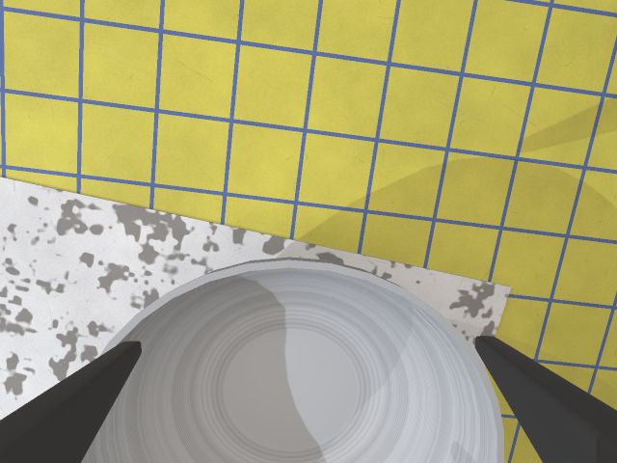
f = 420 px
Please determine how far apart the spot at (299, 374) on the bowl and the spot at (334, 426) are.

I'd say 3.8 centimetres.

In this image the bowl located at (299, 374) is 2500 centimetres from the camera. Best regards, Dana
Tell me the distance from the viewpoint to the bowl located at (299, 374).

About 23.1 centimetres, going by the photo. Is 2500 centimetres a typo?

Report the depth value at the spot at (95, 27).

About 19.7 centimetres.

